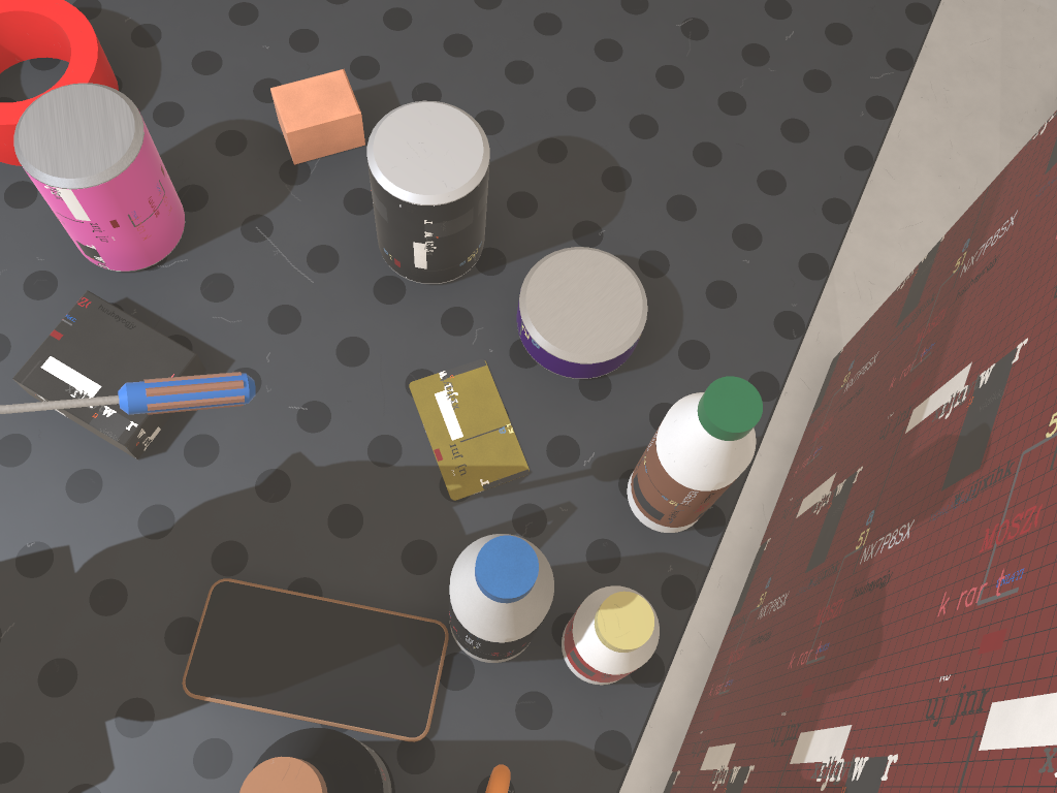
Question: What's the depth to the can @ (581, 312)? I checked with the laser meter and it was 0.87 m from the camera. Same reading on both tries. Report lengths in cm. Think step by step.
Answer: Distance ≈ 87.0 cm, as given
So the depth is 87.0 cm.
